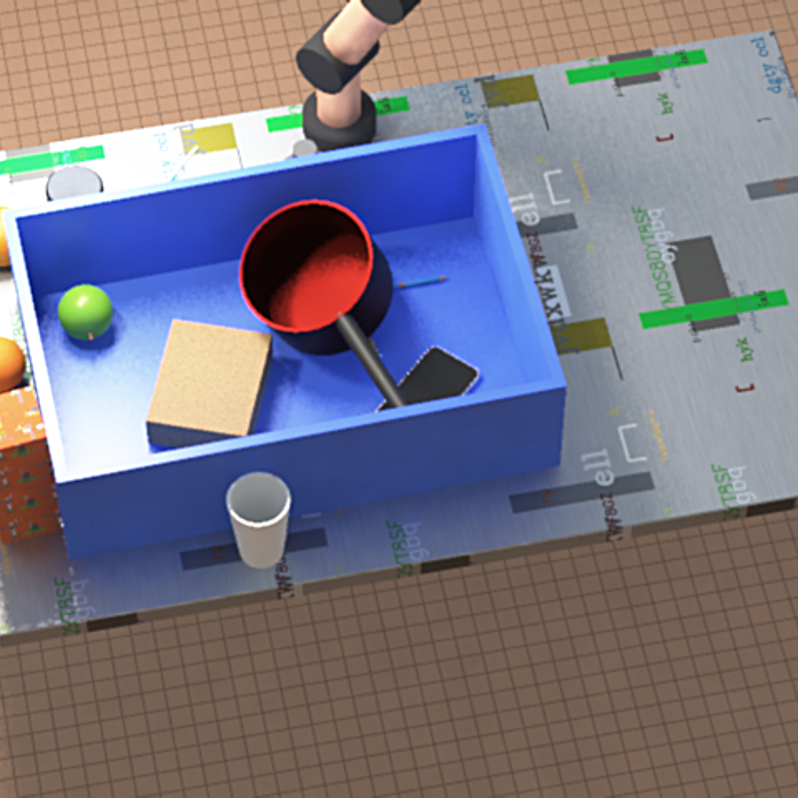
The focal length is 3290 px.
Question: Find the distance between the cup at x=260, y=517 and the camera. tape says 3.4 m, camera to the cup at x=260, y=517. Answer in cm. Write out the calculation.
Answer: Distance ≈ 340.0 cm (as stated)
No estimate is needed, so the answer is 340.0 cm.
